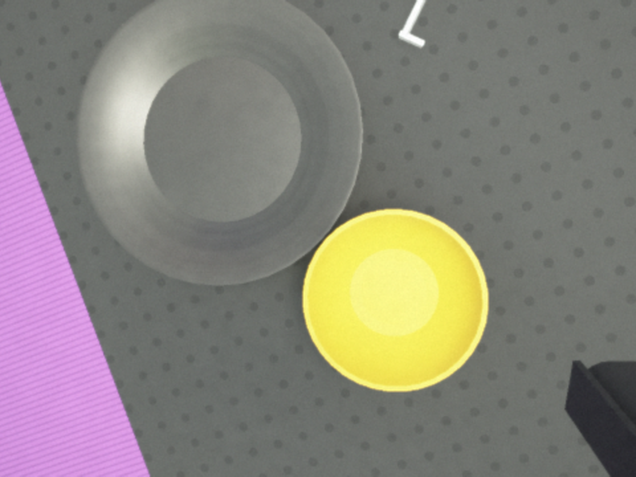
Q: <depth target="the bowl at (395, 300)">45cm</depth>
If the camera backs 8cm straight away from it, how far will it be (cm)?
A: It works out to 53cm.
